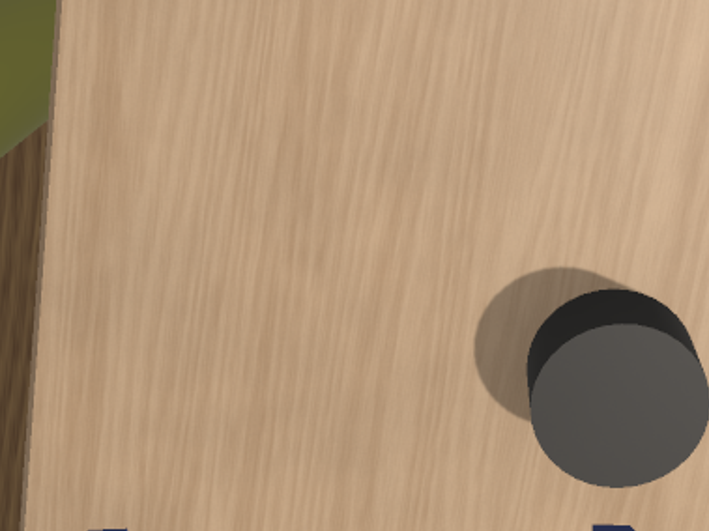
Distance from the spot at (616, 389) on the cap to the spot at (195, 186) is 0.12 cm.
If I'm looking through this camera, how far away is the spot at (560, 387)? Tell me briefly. Looks like 0.35 metres.
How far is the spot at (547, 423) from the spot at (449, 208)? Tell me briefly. Roughly 0.06 metres.
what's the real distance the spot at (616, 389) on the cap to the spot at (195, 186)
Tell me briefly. About 0.12 metres, going by the photo. Is 0.12 cm a typo?
